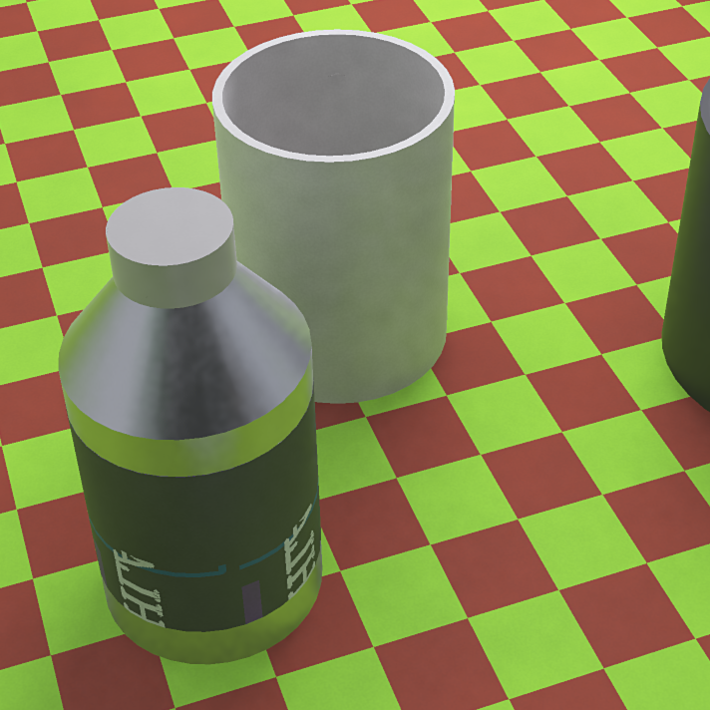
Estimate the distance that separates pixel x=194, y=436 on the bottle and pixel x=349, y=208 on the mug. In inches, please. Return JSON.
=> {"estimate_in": 4.3}
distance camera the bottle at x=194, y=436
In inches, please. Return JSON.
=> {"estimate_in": 13.5}
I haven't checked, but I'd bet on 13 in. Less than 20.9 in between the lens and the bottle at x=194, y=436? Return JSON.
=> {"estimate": true}
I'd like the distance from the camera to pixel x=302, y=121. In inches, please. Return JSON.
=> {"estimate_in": 19.1}
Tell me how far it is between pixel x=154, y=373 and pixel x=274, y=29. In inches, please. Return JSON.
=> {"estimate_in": 13.8}
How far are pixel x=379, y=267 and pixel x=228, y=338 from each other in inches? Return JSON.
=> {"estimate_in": 4.2}
